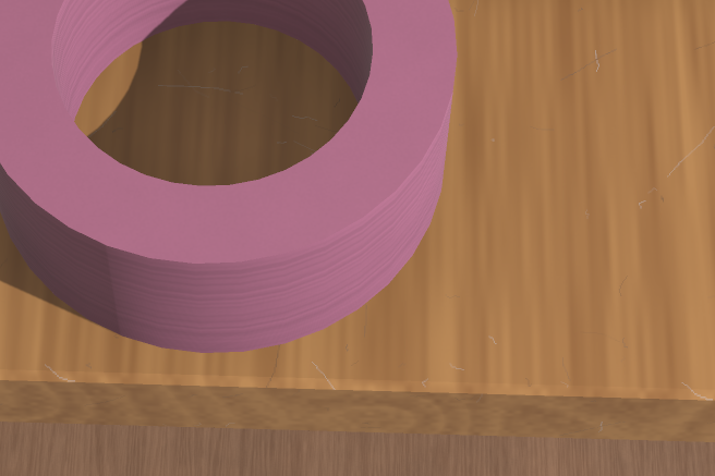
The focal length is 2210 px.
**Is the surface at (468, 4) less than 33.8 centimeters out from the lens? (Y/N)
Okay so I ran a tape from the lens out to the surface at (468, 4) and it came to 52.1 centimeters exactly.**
N

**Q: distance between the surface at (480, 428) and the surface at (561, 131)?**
about 7 centimeters

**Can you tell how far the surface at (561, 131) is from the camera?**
about 50.6 centimeters

